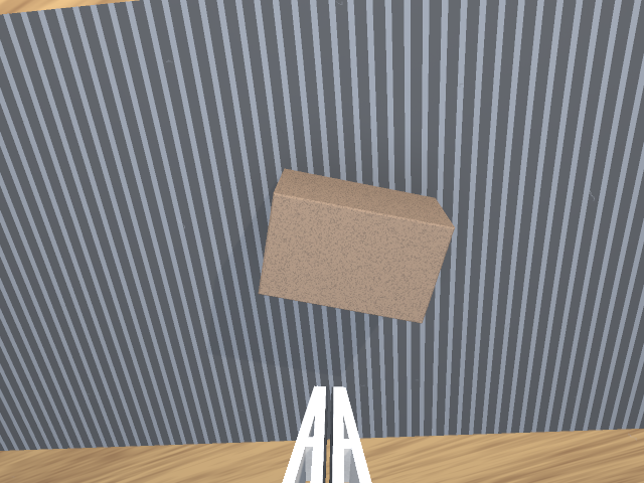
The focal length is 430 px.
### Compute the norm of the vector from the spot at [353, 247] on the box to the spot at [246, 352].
It's about 14.1 cm.

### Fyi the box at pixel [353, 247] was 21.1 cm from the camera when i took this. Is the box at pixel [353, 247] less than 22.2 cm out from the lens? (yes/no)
Yes

